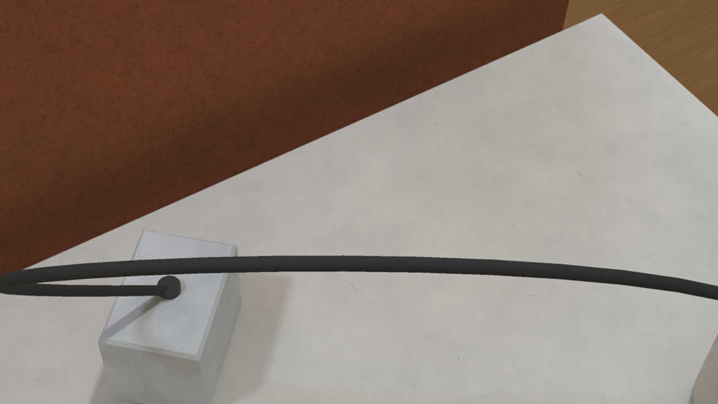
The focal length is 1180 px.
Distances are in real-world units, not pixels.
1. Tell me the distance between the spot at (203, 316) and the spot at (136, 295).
0.039 meters
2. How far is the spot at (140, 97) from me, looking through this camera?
0.755 meters
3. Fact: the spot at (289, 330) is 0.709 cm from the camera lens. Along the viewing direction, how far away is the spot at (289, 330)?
That 0.709 cm doesn't fit this picture. I'd estimate 0.709 meters.
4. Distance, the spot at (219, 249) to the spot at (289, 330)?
0.075 meters
